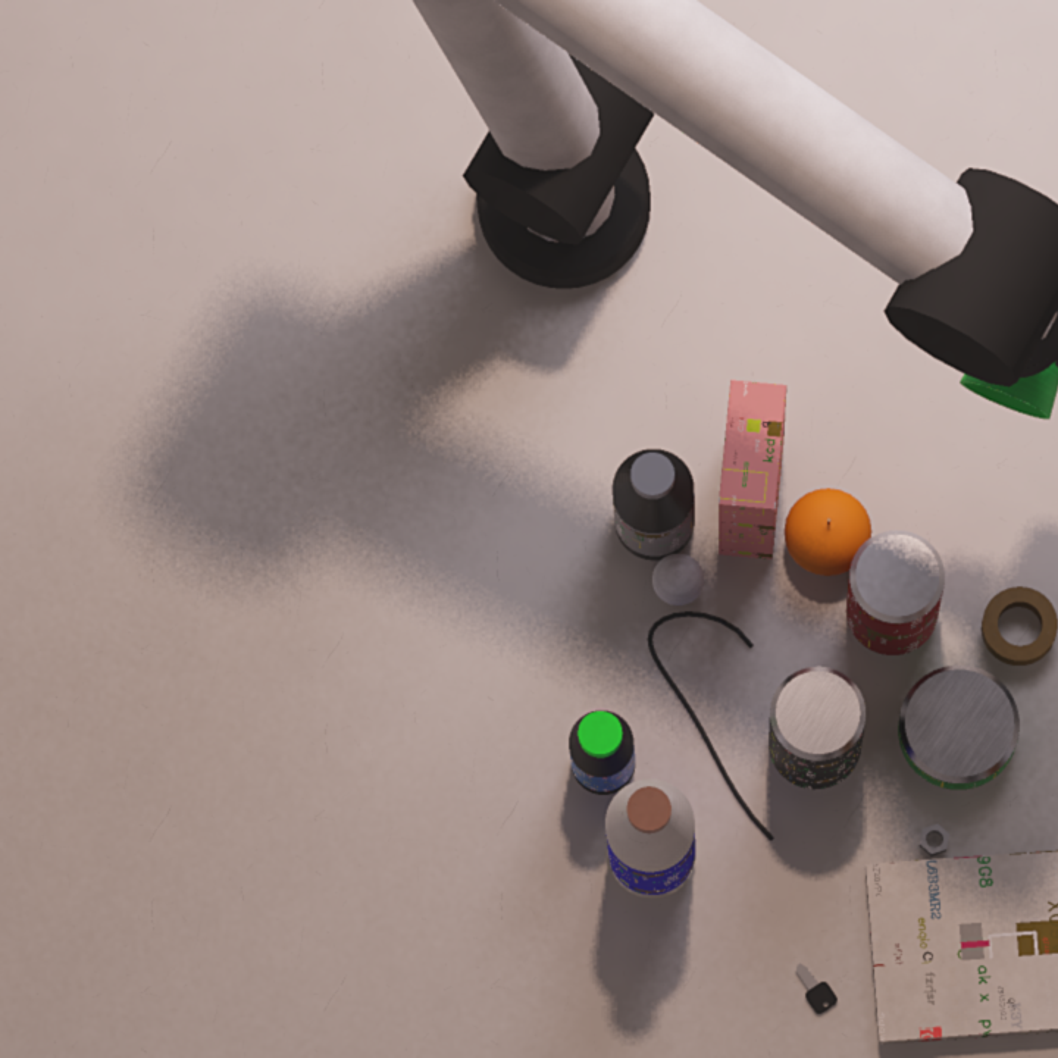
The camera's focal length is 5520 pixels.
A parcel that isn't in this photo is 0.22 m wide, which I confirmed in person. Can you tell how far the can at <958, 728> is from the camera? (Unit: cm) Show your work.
Real size: about 8.5 cm
Edge pixels: (898, 728), (1019, 728)
Size in the image = 1019 - 898 = 121 px
Depth = focal length * real size / size in the image = 5520 * 8.5 / 121 = 387.8 cm
